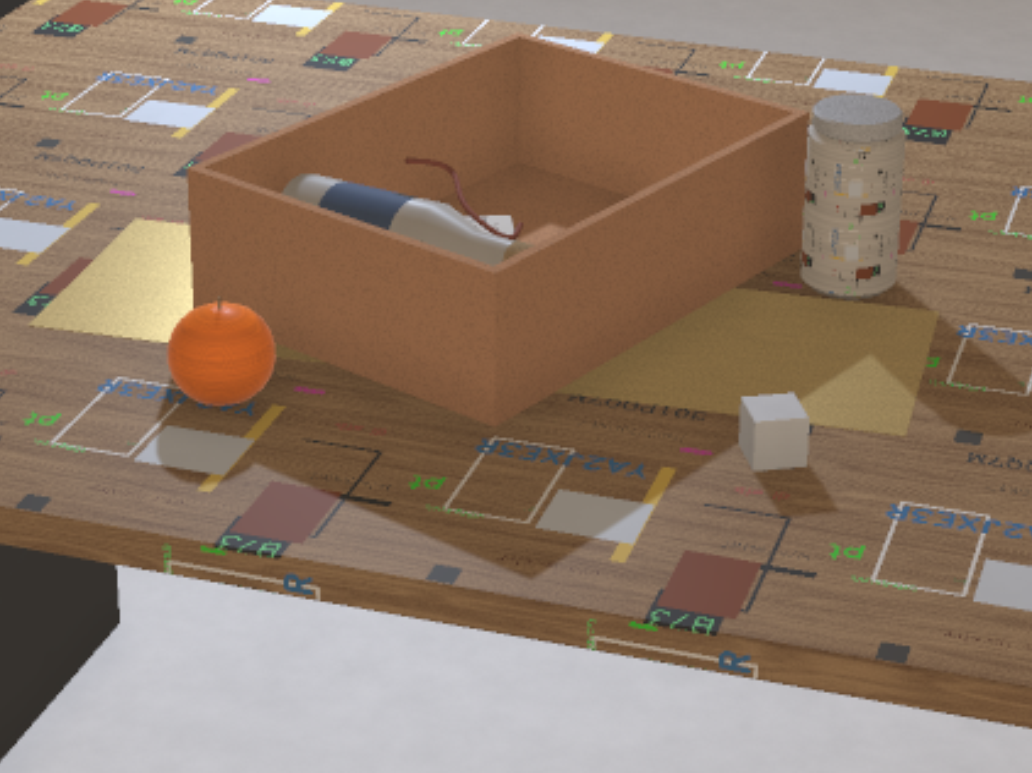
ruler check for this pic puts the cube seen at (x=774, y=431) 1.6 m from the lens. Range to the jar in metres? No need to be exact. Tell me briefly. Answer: Depth: 1.8 m.
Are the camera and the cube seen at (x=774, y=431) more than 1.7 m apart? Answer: No.
